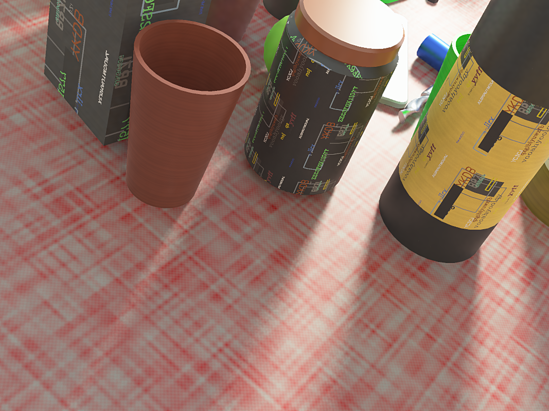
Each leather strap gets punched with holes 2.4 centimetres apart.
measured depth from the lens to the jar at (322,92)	49 centimetres
